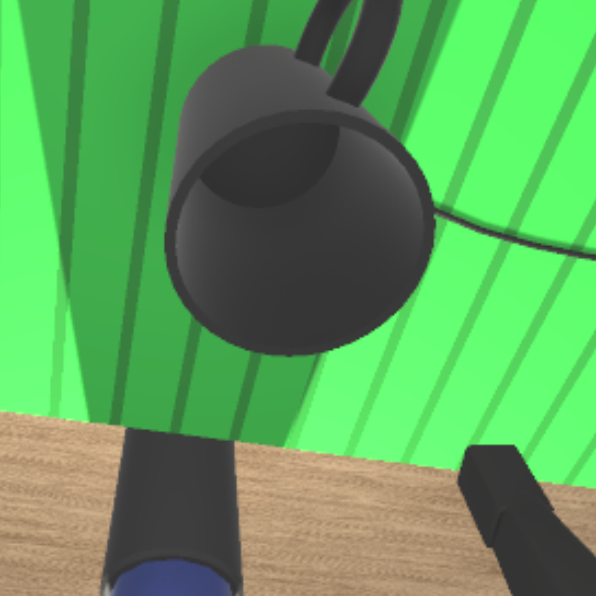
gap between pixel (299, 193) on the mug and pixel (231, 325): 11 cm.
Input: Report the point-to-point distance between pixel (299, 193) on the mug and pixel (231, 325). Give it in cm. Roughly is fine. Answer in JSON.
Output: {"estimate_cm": 11}
